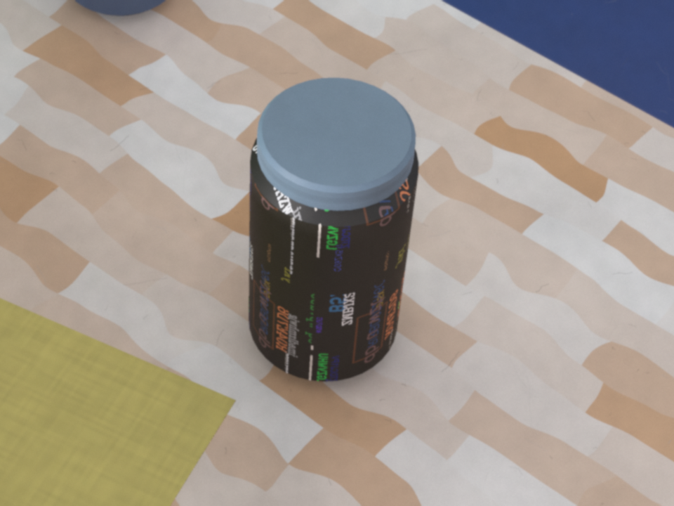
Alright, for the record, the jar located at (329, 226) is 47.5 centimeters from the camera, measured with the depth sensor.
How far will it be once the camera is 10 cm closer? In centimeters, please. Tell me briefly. It works out to 37.5 cm.
